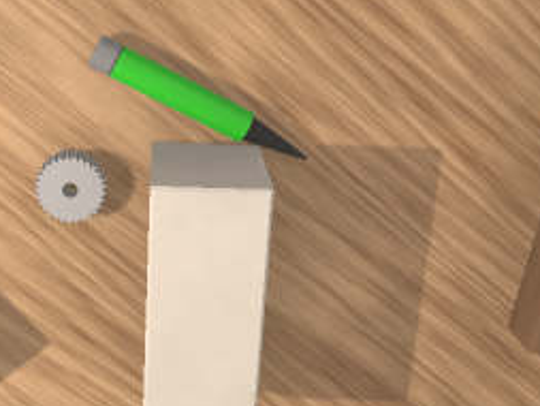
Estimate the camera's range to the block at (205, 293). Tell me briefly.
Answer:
It's 34.3 centimetres away.
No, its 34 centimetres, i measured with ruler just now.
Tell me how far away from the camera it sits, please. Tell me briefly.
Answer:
Depth: 34 centimetres.
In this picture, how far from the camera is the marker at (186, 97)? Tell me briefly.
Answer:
35.9 centimetres from the camera.
